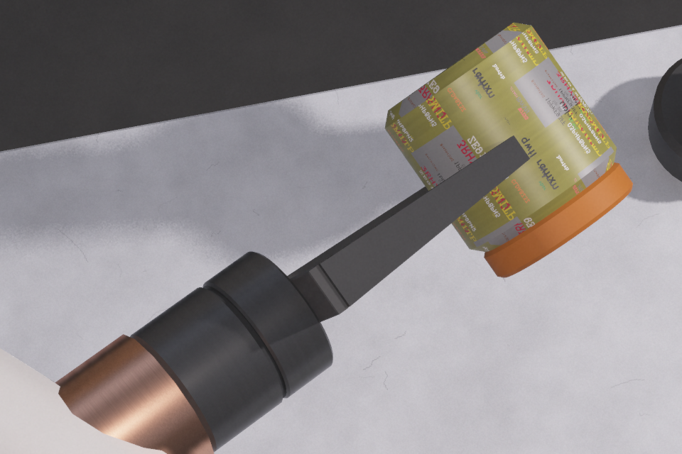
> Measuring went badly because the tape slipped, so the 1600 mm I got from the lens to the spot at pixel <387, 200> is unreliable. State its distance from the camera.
1333 mm.
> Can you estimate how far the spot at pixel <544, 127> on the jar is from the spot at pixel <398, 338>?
280 mm.
